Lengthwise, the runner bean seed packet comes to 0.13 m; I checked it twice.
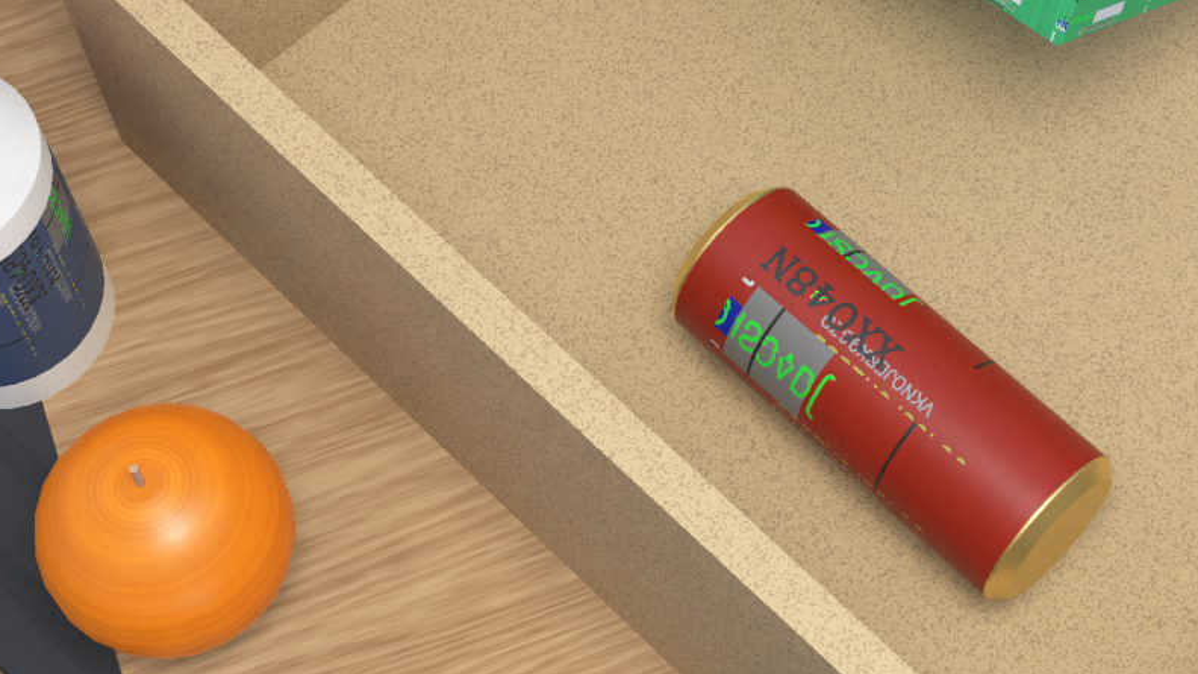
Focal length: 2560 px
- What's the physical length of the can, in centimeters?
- 13.8 cm
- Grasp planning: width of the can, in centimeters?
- 5.2 cm
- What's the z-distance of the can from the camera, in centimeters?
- 72.1 cm
